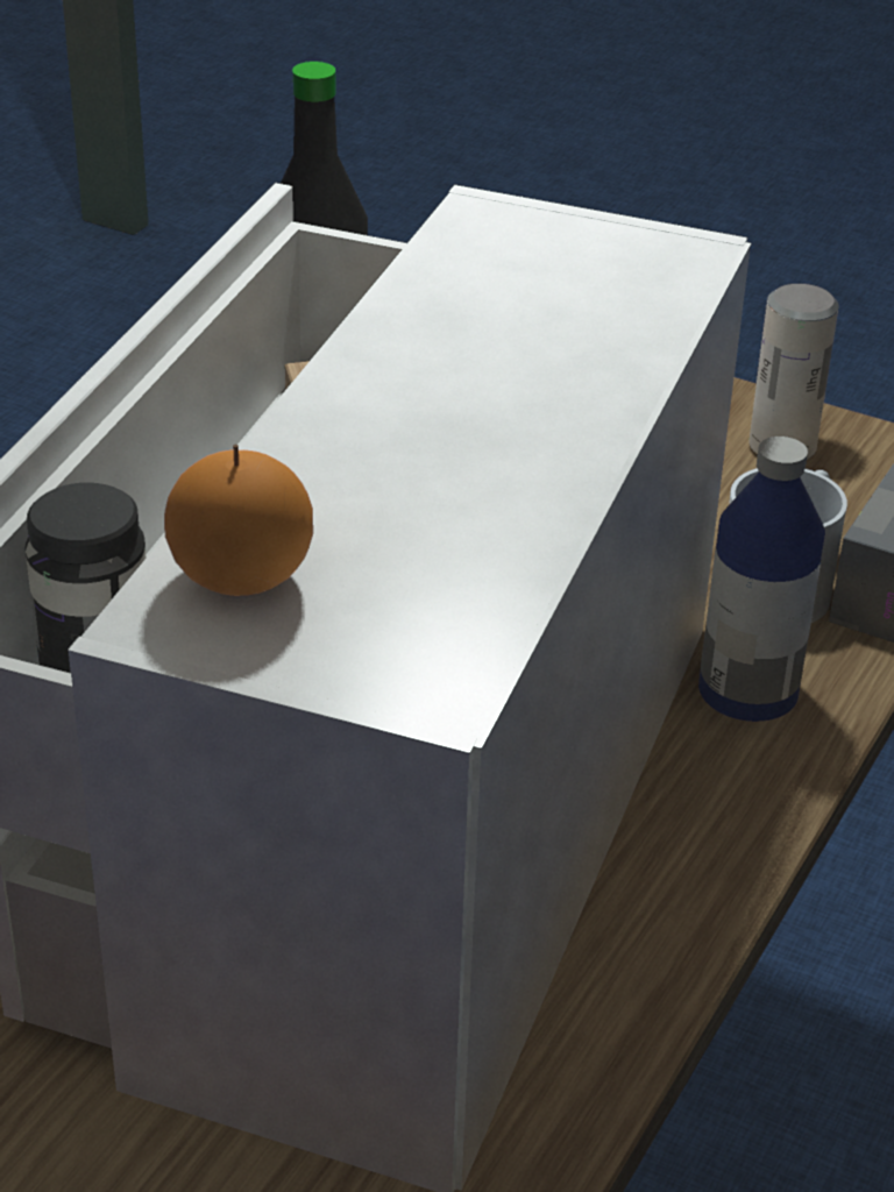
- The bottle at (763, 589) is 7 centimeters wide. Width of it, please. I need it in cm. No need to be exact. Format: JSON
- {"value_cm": 7}
